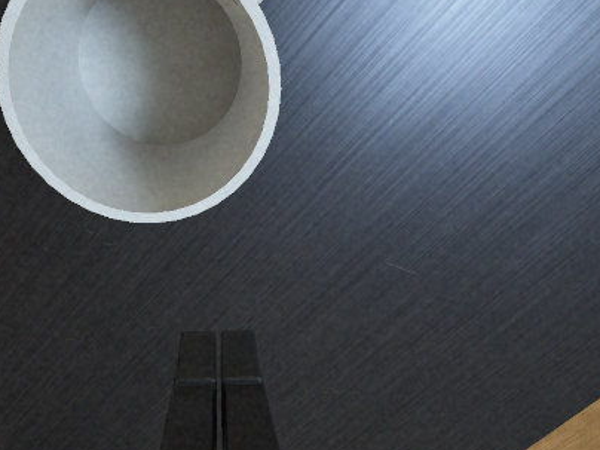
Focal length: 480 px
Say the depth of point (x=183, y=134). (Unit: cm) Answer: 20.1 cm.
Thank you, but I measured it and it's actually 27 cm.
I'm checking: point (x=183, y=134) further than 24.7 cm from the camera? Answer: Yes.
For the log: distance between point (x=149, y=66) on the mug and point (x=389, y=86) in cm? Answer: 13.6 cm.
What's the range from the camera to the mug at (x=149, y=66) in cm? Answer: 25.2 cm.
